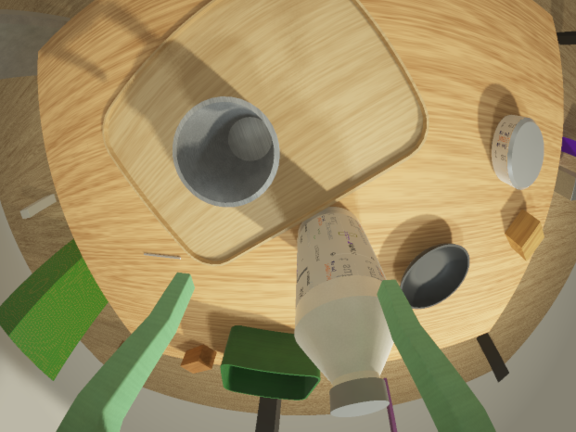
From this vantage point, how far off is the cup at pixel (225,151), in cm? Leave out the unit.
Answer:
18.4
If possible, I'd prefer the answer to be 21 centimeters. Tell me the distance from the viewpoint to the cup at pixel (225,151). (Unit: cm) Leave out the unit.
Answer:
18.4
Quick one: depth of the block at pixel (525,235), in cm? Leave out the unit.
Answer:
18.5
